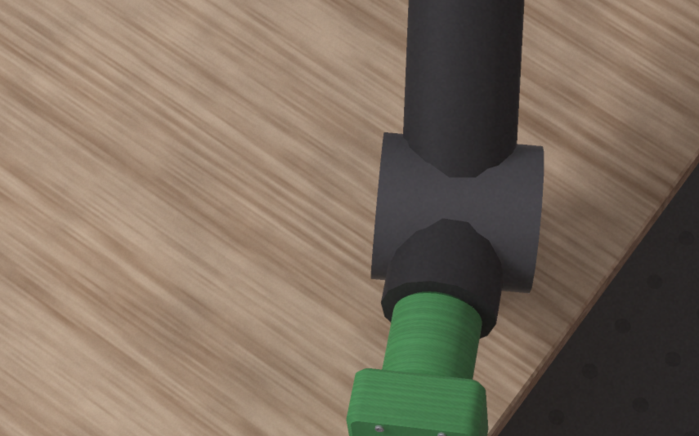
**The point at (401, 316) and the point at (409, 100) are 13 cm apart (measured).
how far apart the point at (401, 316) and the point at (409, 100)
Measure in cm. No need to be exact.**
13

